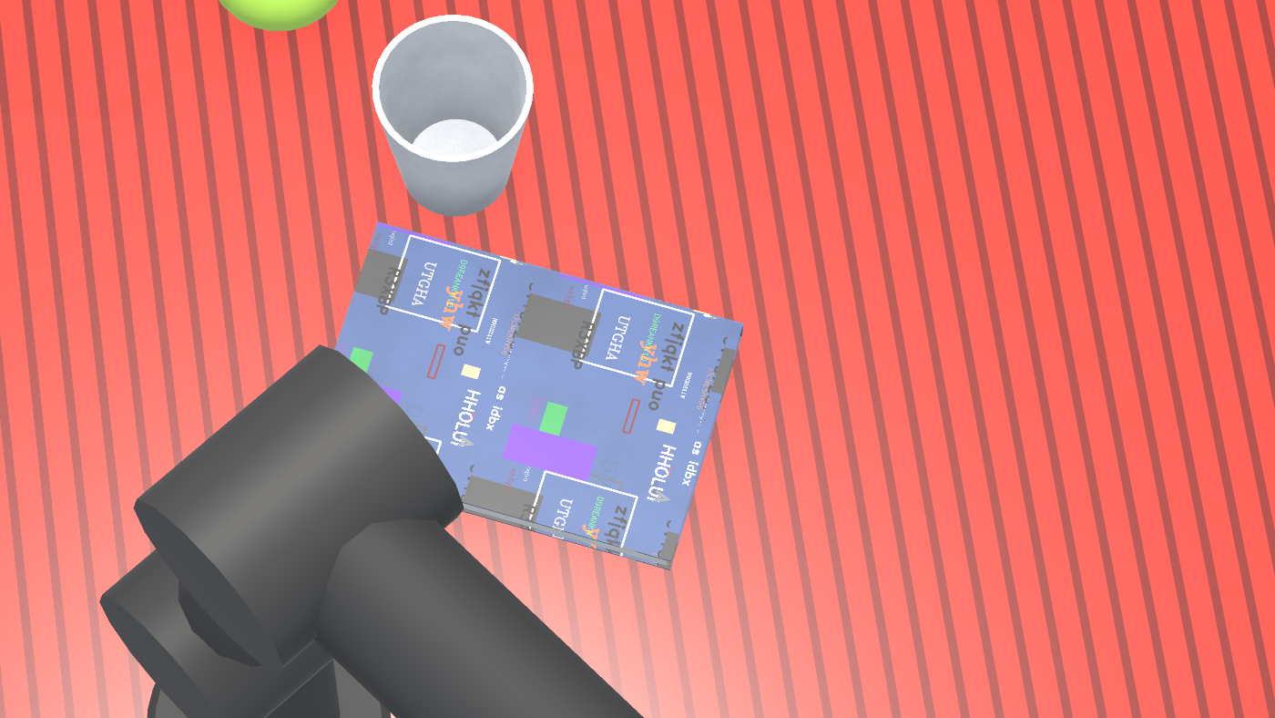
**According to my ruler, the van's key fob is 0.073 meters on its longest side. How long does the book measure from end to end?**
about 0.17 meters

